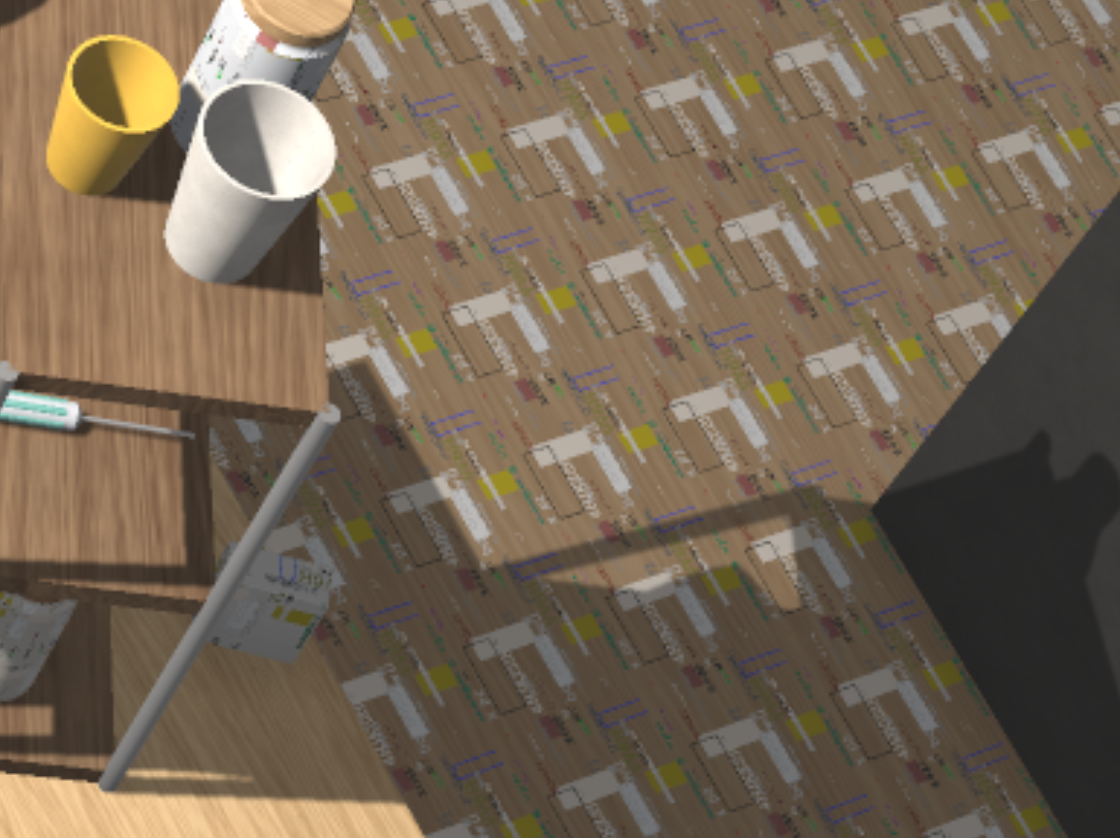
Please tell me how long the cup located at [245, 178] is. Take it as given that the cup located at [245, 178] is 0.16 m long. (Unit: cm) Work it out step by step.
Physical span: about 16.0 cm (from the question)
Answer: 16.0 cm
